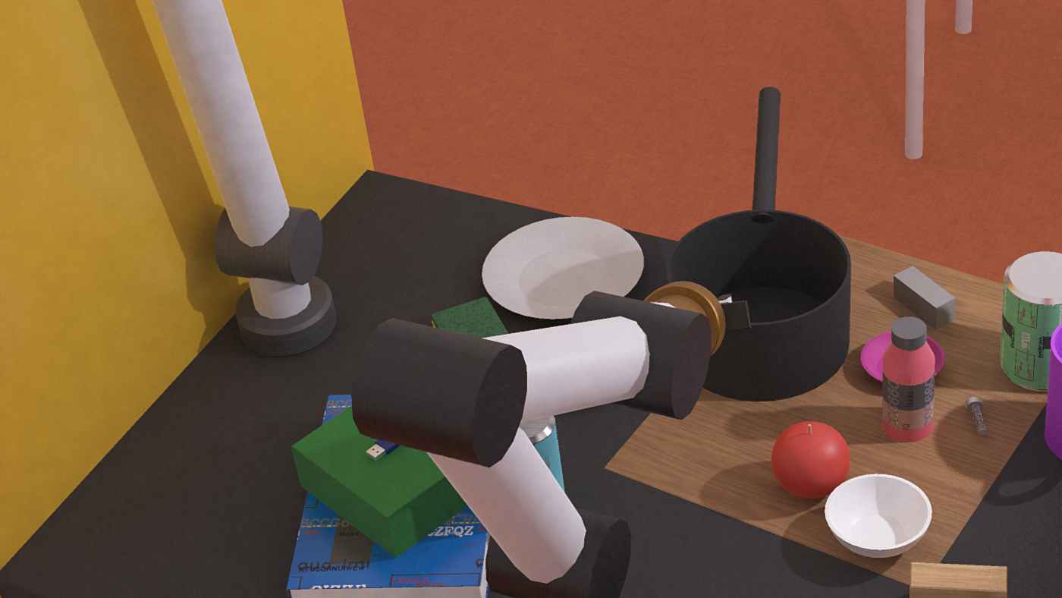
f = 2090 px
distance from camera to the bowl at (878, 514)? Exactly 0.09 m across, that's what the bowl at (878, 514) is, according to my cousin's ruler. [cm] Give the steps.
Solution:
True size ≈ 9.0 cm (given)
Opposite edges: (825, 516), (931, 516)
Size in the image = 931 − 825 = 106 px
Distance from the camera = focal length × true size ÷ size in the image = 2090 × 9.0 ÷ 106 = 177.5 cm
